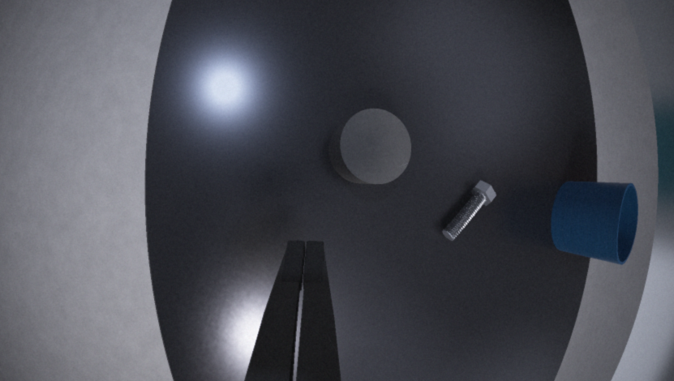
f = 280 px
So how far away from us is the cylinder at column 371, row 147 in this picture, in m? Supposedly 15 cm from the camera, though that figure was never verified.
about 0.164 m
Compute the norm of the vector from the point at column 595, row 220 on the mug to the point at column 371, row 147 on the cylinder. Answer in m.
about 0.247 m
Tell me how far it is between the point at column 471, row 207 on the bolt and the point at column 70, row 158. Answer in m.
about 1.139 m
